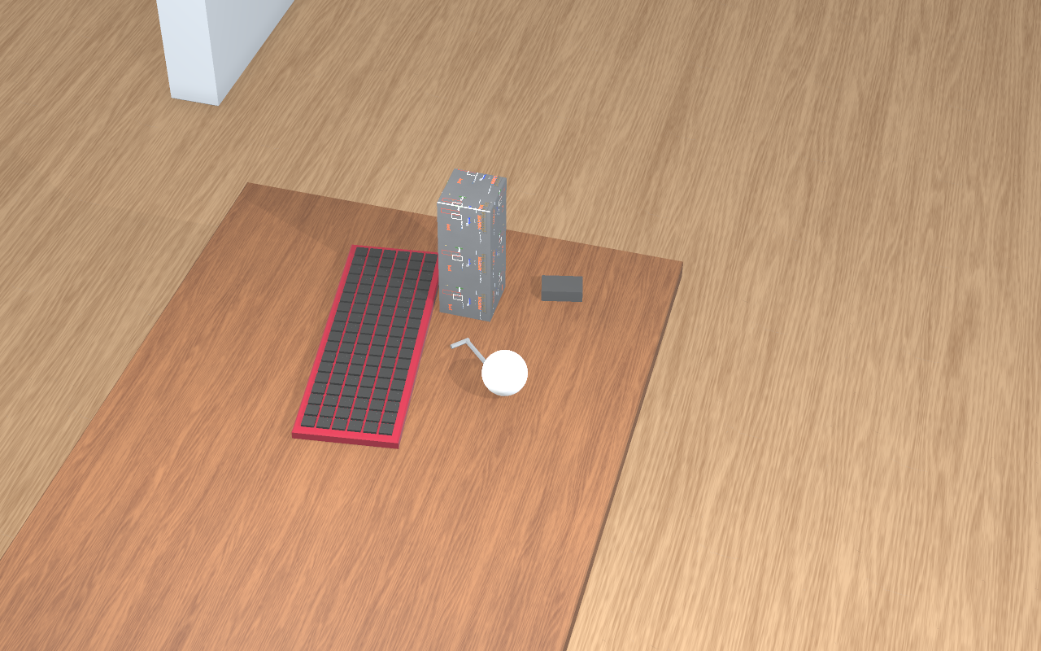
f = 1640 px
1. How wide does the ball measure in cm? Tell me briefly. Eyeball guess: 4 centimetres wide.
The ball: about 5 centimetres.
